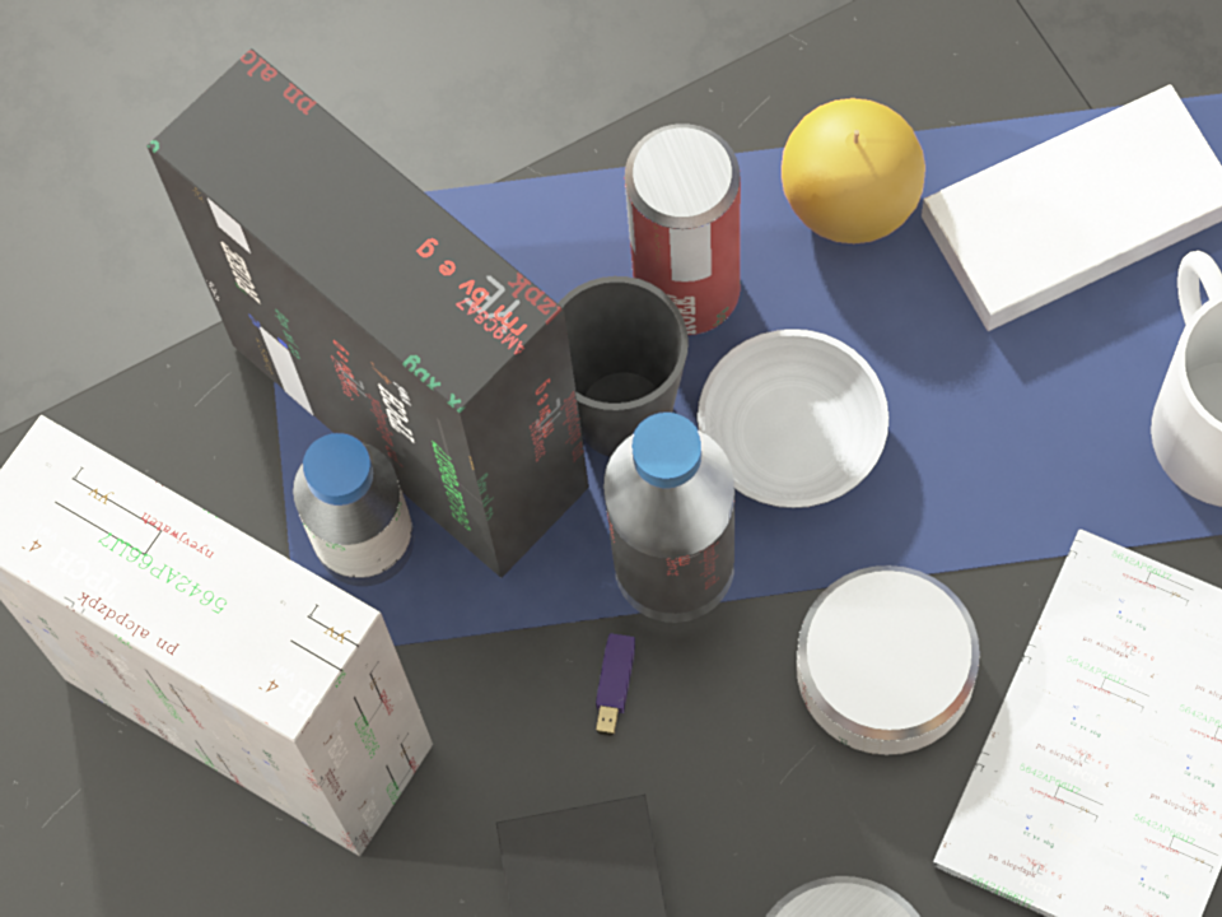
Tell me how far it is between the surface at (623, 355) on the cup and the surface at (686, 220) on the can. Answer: ~0.12 m
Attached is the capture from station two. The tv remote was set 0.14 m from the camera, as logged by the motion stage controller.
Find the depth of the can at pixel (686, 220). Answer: ~1.3 m
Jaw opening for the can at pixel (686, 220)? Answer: ~0.05 m
